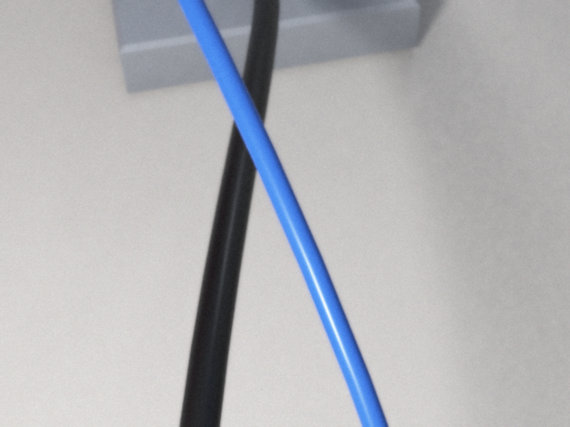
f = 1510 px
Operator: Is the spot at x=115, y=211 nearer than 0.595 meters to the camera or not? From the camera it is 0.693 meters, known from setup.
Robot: no
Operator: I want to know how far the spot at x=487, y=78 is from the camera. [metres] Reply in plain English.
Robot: The depth is 0.725 meters.
